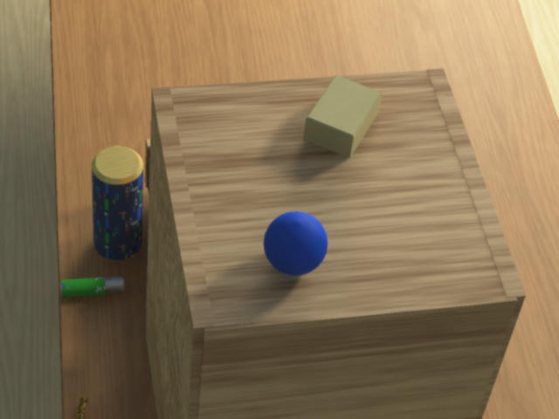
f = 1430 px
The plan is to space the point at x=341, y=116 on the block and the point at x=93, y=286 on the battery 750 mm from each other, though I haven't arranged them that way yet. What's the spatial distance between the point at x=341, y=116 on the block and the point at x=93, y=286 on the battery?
Looks like 444 mm.
